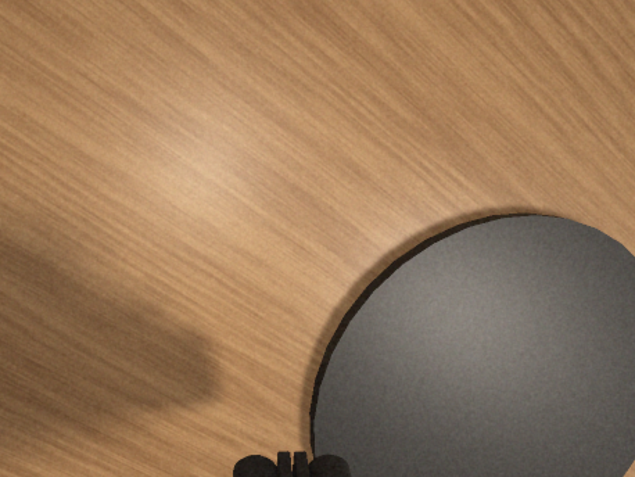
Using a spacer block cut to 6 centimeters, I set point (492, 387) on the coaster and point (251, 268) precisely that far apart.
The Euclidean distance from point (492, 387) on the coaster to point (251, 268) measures 6 centimeters.
